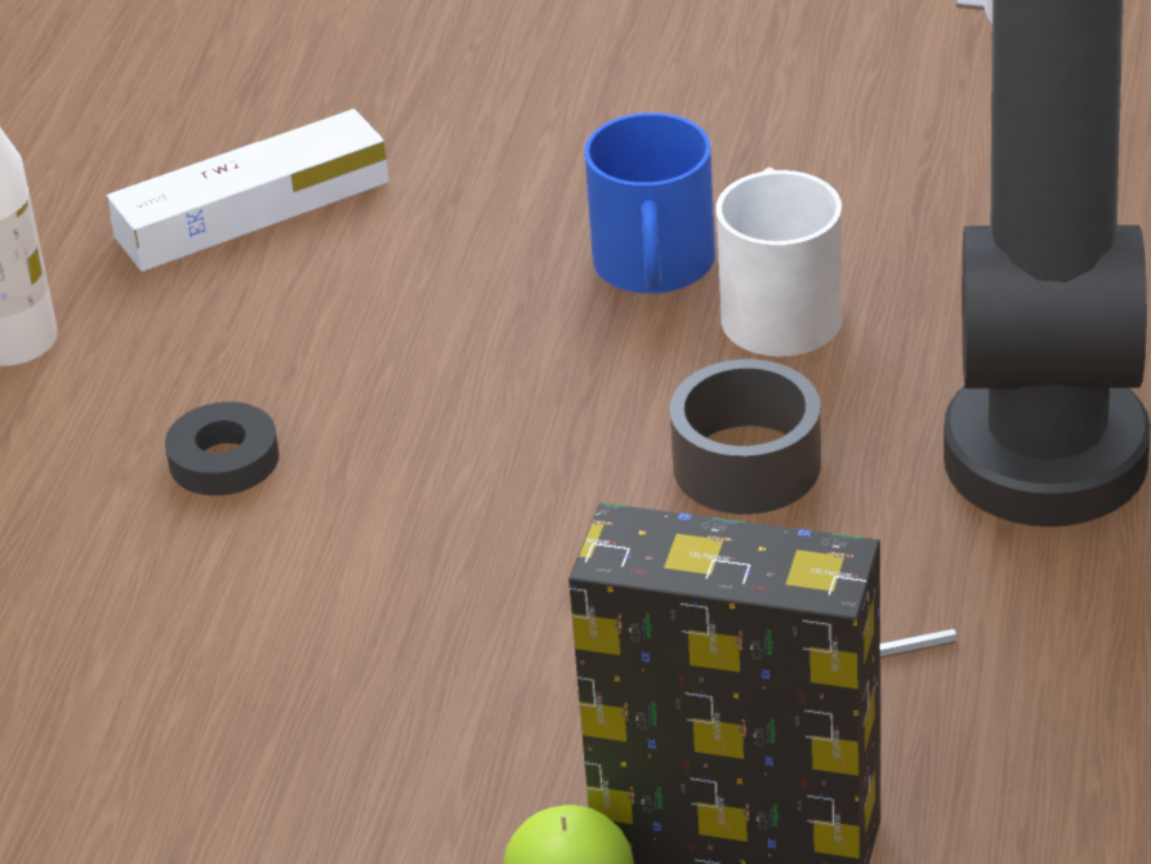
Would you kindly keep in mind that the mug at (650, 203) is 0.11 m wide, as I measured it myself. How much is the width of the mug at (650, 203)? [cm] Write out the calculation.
Real span ≈ 11.0 cm (as stated)
So the width is 11.0 cm.
